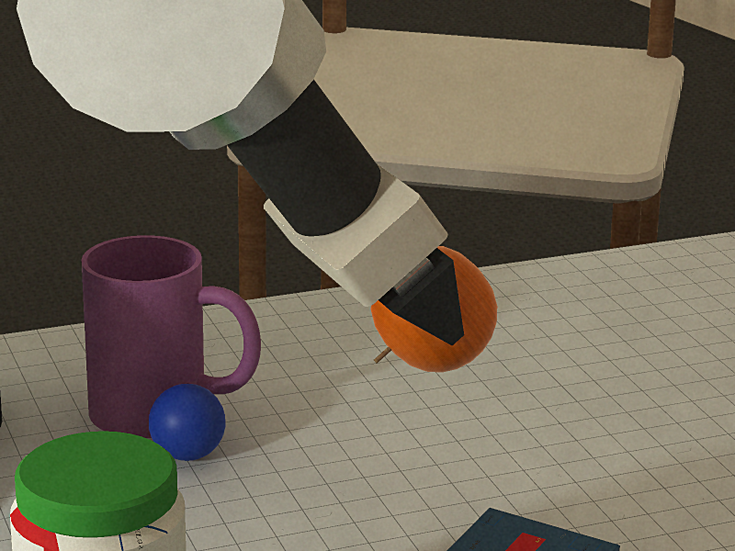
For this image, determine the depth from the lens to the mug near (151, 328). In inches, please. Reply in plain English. Its depth is about 44.2 inches.
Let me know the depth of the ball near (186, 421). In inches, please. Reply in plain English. Looks like 43.4 inches.
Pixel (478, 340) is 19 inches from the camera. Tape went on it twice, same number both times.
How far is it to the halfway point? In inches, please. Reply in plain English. That would be 9.5 inches.
